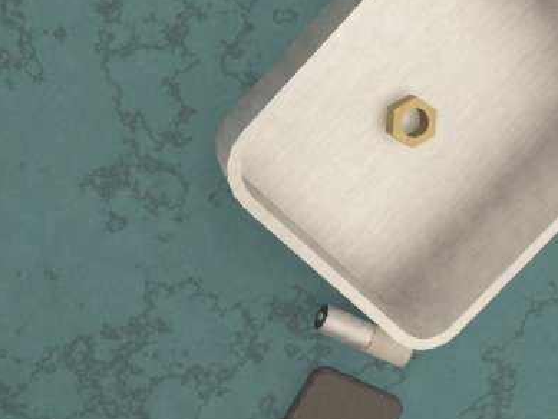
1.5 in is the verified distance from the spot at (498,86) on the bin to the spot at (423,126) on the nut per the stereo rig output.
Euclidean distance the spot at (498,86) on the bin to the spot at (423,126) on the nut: 1.5 in.
